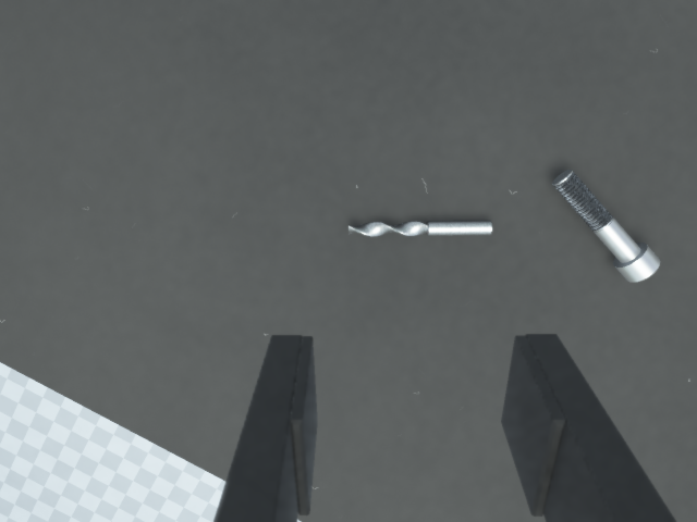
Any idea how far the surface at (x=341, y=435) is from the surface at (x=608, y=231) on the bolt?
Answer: approximately 0.159 metres
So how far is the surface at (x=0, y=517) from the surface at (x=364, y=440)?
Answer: approximately 1.344 metres
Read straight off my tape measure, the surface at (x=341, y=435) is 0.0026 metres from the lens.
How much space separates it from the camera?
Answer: It looks closer to 0.271 metres, so I'd double-check that 0.0026 metres.
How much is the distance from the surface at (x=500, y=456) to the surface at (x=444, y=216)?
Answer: approximately 0.126 metres
